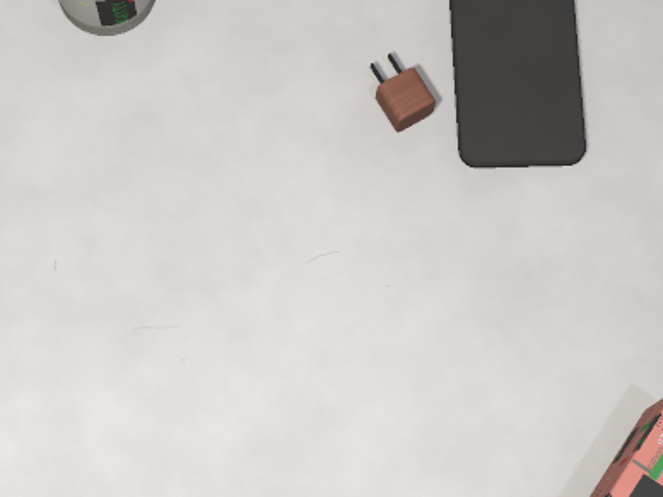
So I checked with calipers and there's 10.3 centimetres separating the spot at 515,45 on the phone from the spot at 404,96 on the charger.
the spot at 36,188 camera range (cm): 118.7
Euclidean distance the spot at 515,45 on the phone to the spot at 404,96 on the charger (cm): 10.3
